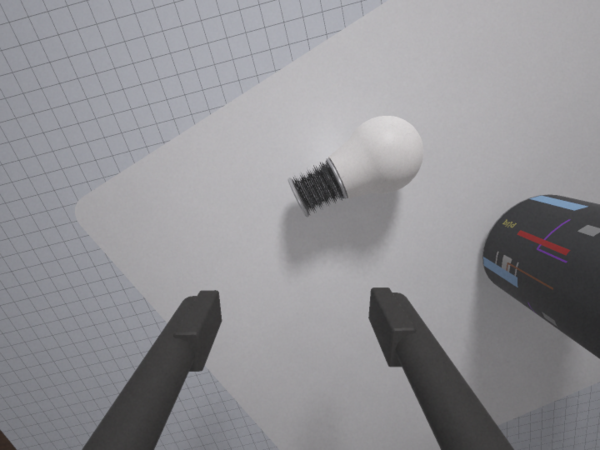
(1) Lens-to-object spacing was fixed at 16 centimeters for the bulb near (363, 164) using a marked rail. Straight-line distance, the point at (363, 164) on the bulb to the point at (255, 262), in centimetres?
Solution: 11.4 centimeters
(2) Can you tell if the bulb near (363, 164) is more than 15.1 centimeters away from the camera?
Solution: yes
